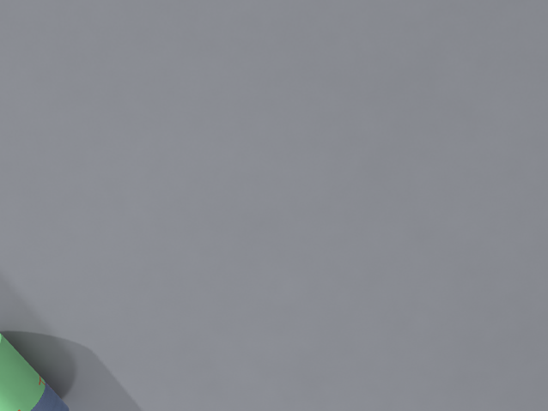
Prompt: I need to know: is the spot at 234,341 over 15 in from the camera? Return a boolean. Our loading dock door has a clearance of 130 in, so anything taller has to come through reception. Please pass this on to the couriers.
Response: false

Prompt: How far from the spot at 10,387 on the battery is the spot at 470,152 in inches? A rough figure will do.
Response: Estimated: 8 in.

